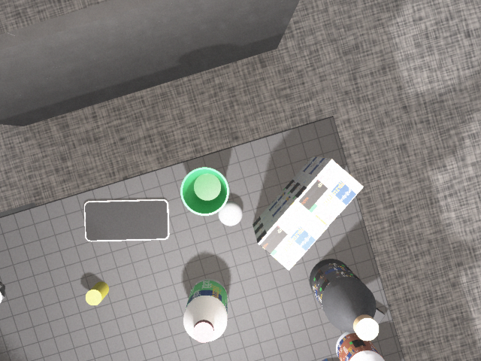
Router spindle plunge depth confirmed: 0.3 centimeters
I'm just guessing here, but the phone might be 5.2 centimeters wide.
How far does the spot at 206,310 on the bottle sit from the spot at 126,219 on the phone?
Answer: 24.8 centimeters
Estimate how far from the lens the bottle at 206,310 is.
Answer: 94.6 centimeters
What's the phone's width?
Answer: 7 centimeters
